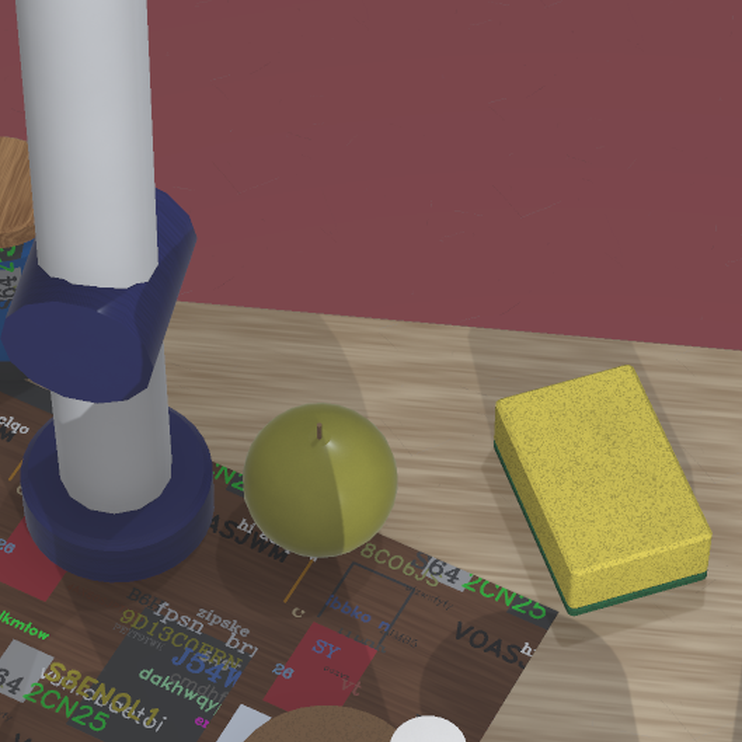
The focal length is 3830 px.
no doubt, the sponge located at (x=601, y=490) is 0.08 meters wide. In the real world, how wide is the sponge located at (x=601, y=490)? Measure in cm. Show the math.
True size = 8.0 cm (from the question)
Answer: 8.0 cm
